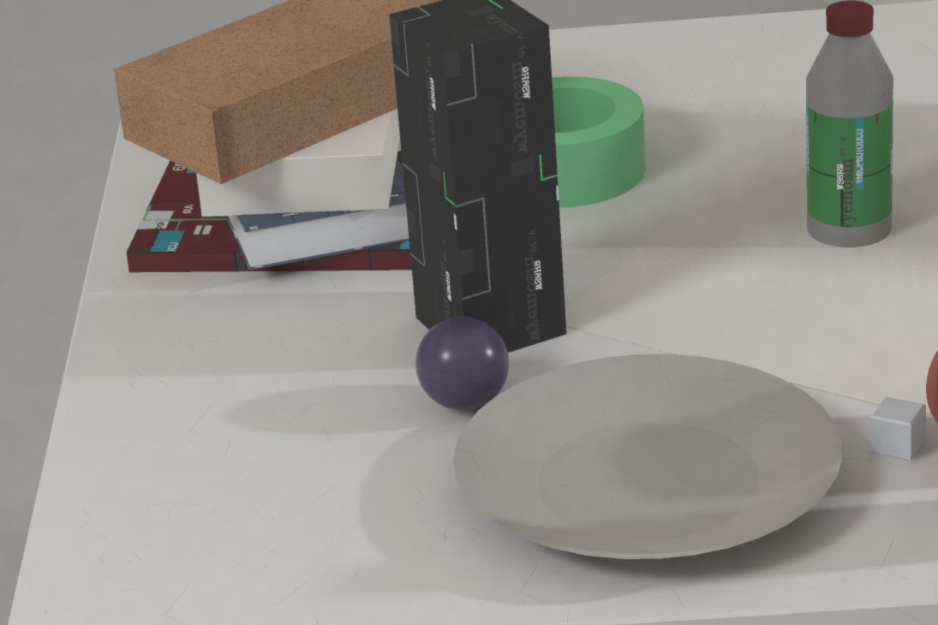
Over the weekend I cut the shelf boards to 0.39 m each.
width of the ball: 0.06 m
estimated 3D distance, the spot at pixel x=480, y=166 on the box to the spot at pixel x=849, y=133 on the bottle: 0.27 m
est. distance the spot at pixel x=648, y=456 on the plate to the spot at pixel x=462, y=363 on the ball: 0.12 m
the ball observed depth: 1.58 m
